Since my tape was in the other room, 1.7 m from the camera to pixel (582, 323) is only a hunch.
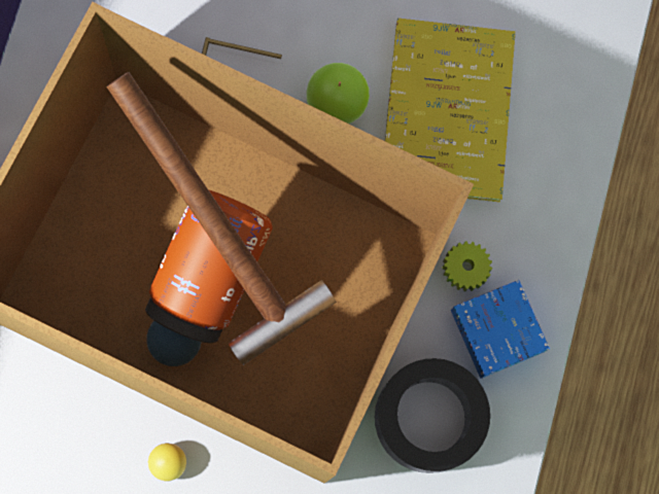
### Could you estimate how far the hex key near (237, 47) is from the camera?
Roughly 1.6 m from the viewpoint.

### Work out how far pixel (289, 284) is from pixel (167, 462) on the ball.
Approximately 0.23 m.

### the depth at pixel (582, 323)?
It's about 2.23 m away.

